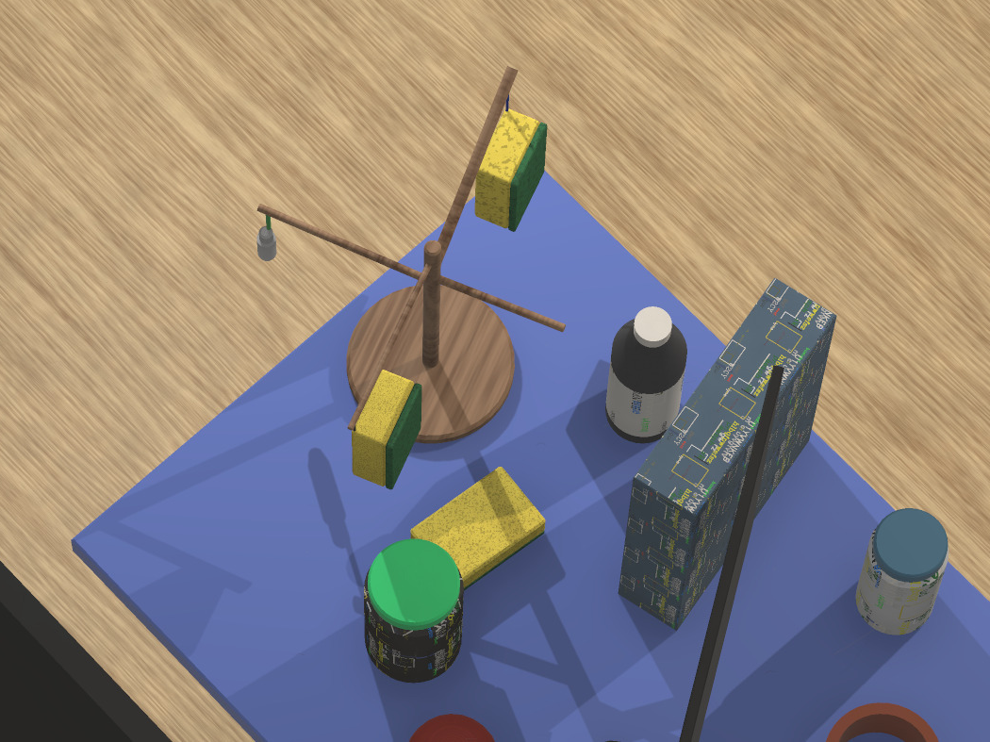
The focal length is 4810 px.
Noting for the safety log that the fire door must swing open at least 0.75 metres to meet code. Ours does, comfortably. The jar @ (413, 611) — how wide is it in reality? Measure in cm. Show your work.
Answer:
Depth ≈ 379.9 cm
Opposite edges: (364, 610), (462, 610)
Apparent span = 462 - 364 = 98 px
Actual span = depth · apparent span / focal length = 379.9 · 98 / 4810 = 7.7 cm
